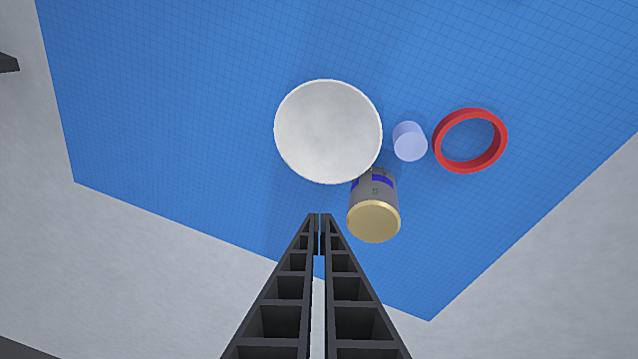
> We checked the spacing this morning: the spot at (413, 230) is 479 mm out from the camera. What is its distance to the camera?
479 mm
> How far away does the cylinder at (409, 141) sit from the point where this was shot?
348 mm
